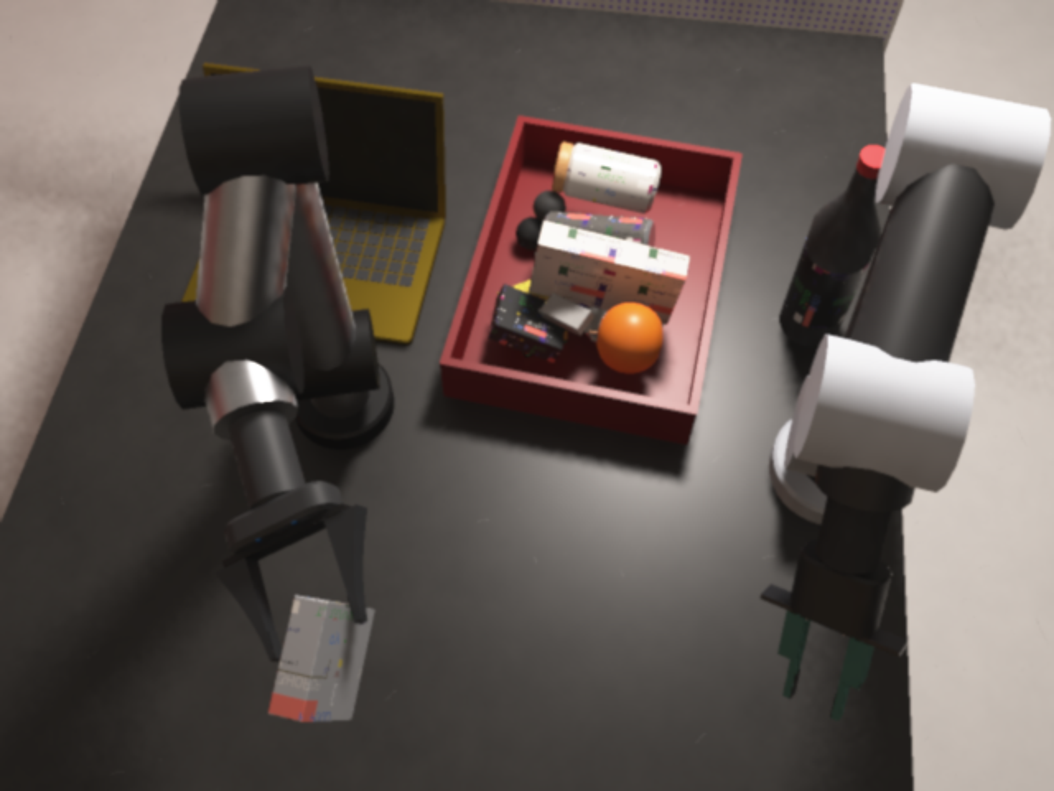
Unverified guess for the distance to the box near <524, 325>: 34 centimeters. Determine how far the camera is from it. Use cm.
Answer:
Roughly 128.1 centimeters.
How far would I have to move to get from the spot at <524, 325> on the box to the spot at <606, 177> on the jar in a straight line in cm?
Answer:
Roughly 21.9 centimeters.
